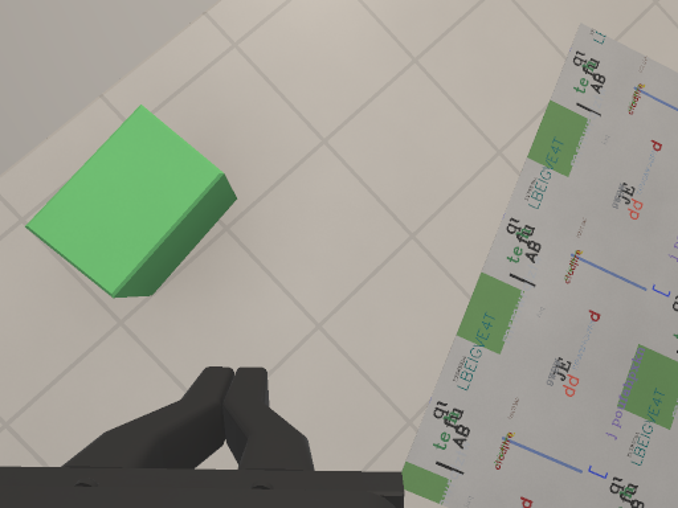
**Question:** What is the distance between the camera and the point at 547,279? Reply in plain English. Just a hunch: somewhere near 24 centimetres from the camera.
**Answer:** Approximately 19.4 centimetres.

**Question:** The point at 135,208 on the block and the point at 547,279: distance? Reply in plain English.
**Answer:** Somewhere around 15.9 centimetres.

